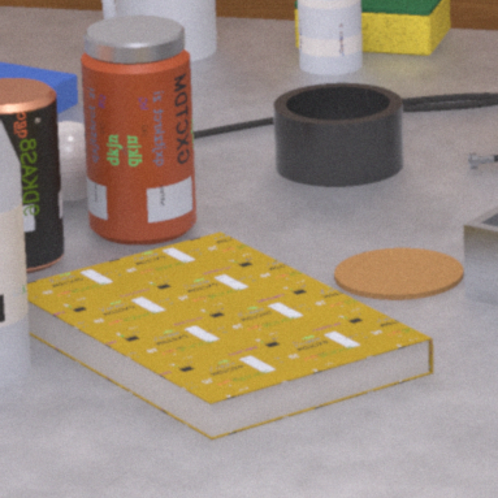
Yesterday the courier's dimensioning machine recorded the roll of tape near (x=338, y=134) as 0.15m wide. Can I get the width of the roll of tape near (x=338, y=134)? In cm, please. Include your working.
True size = 15.0 cm (your figure)
So the width is 15.0 cm.
